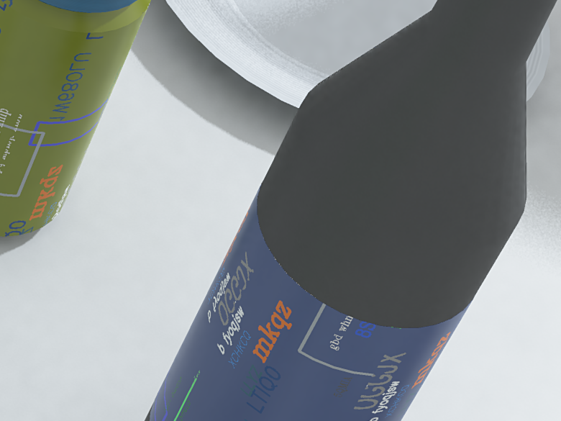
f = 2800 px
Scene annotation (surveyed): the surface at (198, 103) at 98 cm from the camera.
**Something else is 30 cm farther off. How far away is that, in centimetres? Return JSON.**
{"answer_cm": 128}

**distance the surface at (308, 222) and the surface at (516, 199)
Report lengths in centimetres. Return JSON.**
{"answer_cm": 5.5}

